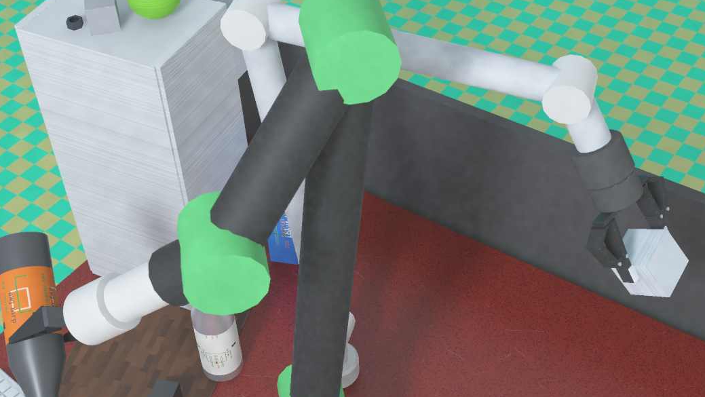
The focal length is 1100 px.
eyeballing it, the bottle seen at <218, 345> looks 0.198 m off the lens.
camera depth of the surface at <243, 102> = 1.971 m
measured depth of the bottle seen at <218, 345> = 1.549 m
